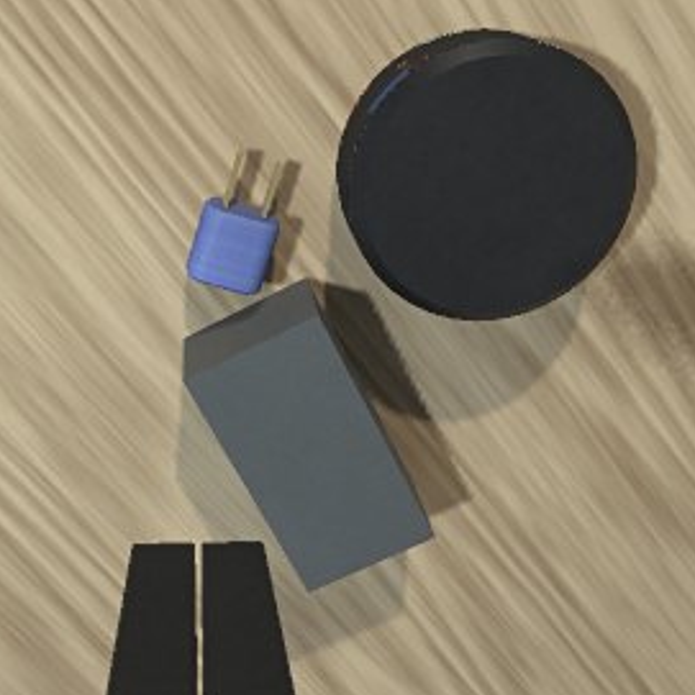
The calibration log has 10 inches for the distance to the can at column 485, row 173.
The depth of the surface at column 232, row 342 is 11 inches.
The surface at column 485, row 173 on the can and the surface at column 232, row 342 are 3 inches apart.
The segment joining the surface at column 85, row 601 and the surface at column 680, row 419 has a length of 8 inches.
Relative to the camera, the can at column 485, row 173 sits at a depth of 10 inches.
